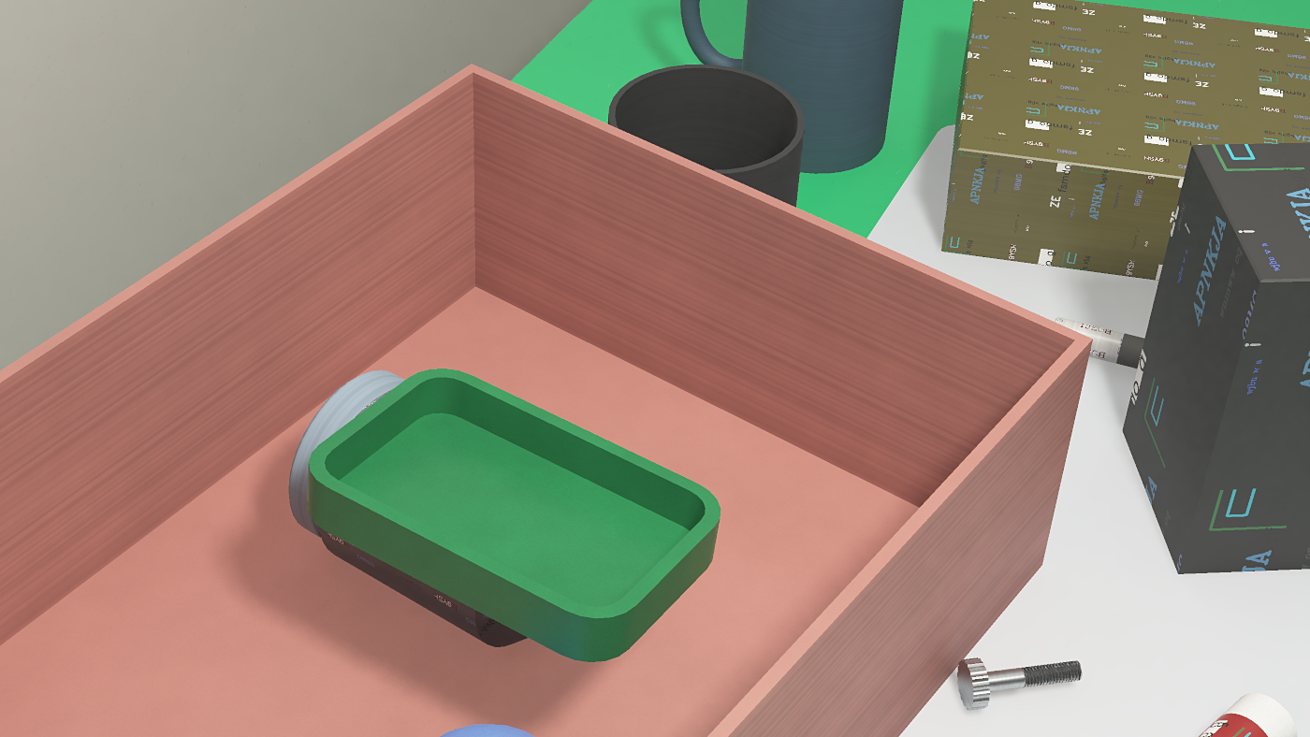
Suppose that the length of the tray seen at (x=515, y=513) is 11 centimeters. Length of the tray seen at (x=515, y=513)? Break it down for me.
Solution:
Physical size ≈ 11.0 cm (from the question)
No estimate is needed, so the answer is 11.0 cm.
